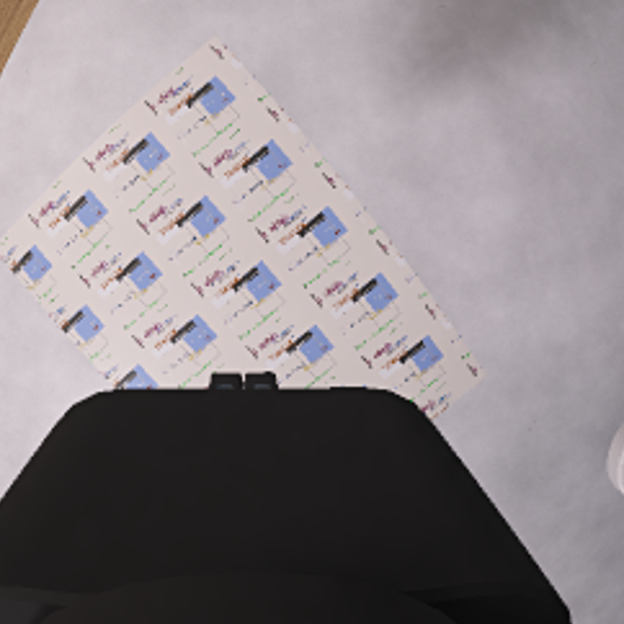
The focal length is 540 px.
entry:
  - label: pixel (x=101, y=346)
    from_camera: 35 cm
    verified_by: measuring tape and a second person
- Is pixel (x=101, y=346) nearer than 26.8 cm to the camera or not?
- nope
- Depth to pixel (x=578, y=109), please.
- 33.8 cm
